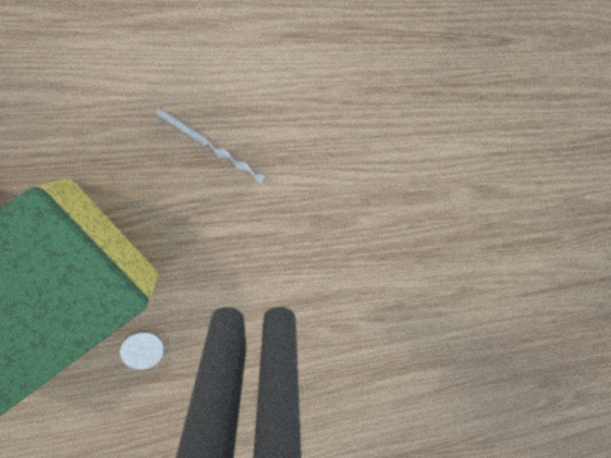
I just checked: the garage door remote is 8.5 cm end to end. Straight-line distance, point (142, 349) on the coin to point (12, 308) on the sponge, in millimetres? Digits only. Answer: 65
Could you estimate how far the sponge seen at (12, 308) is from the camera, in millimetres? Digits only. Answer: 124
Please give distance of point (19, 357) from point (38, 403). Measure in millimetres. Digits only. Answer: 61
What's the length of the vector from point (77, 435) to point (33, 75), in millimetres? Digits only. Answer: 177
